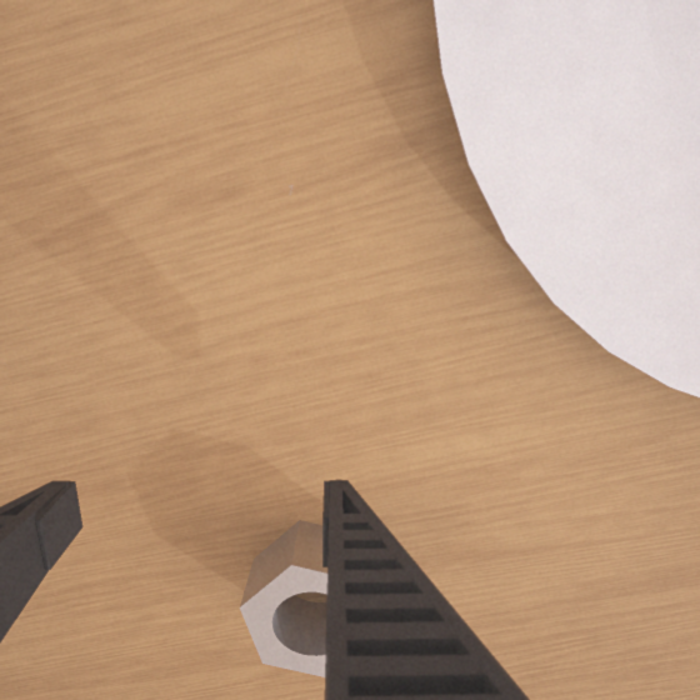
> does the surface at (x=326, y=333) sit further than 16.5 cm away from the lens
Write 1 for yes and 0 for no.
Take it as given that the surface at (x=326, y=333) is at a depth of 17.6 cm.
1
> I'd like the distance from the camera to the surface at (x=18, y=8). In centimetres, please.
14.7 cm
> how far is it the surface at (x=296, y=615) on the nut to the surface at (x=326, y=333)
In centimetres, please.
11.8 cm
